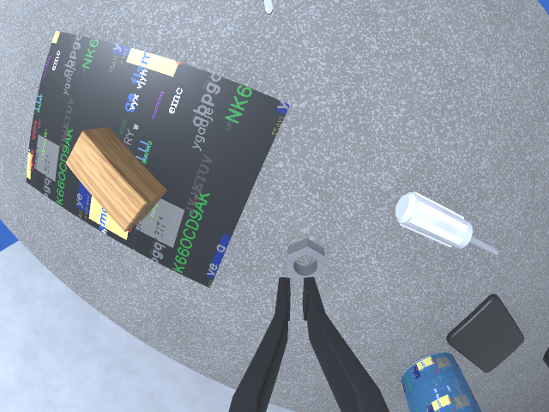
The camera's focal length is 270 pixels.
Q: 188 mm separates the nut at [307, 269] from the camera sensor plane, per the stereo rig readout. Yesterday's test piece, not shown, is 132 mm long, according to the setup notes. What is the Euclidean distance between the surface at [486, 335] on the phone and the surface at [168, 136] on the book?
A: 347 mm
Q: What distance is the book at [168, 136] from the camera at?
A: 156 mm
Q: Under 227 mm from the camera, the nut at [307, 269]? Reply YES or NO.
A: YES
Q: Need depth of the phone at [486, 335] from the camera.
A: 201 mm
